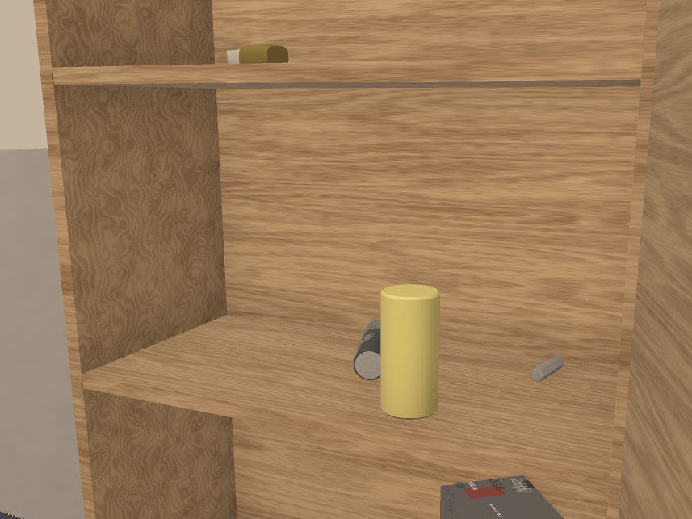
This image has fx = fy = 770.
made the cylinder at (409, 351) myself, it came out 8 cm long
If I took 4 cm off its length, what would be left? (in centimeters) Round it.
4 cm.
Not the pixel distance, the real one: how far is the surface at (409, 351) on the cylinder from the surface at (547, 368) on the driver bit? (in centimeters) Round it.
13 cm.
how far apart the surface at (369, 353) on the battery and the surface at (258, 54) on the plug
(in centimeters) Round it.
21 cm.
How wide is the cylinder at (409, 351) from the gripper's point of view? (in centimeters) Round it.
3 cm.
